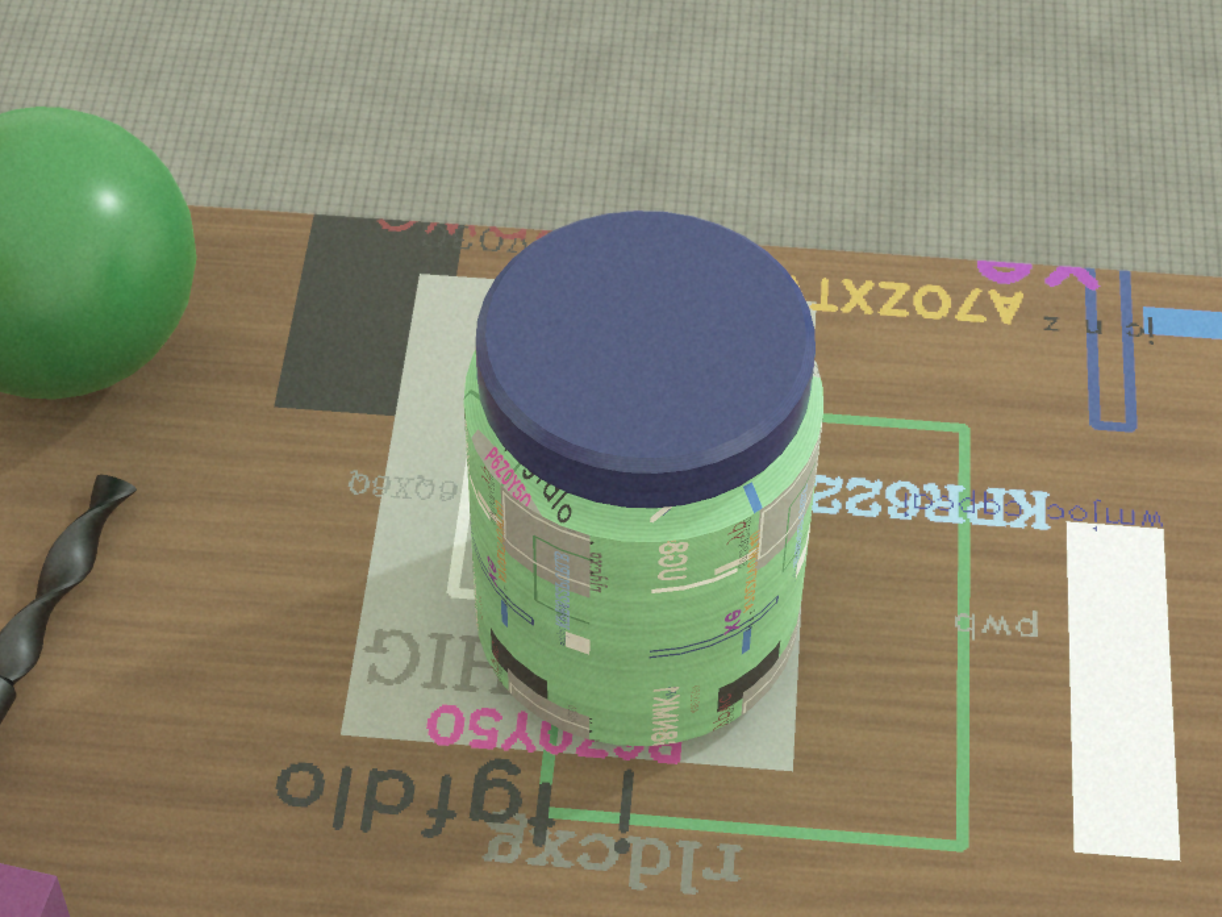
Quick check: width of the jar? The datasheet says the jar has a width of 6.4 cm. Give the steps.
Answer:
Real size ~ 6.4 cm (from the question)
Answer: 6.4 cm
